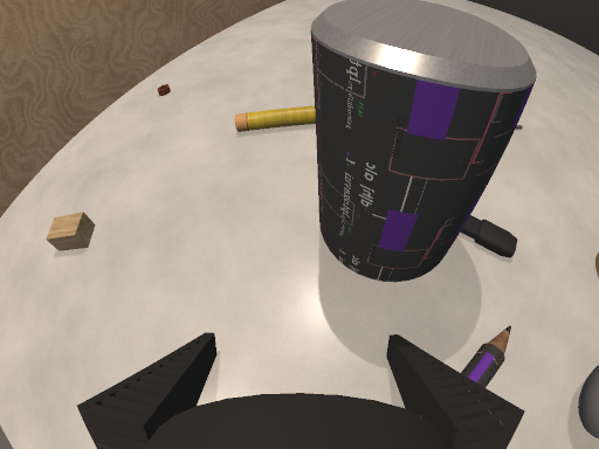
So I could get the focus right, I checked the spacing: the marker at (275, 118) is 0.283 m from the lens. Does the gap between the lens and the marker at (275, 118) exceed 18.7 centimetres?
Yes
